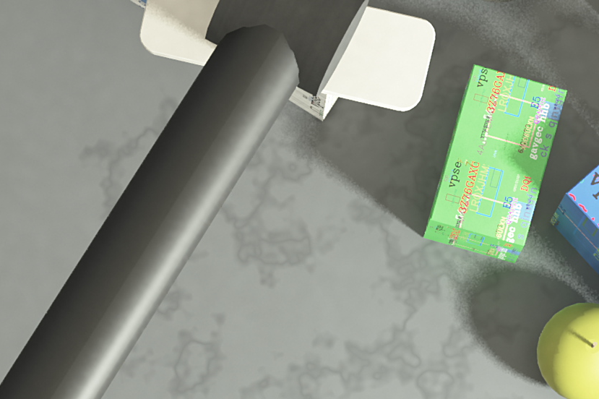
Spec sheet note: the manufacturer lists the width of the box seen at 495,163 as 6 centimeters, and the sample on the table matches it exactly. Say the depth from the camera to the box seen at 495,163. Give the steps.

True size ≈ 6.0 cm (your figure)
Opposite edges: (448, 150), (542, 177)
Size in pixels = sqrt((542 - 448)^2 + (177 - 150)^2) = 98 px
Focal length ≈ 3410 px
Distance from the camera = focal length * true size / size in pixels = 3410 * 6.0 / 98 = 208.8 cm
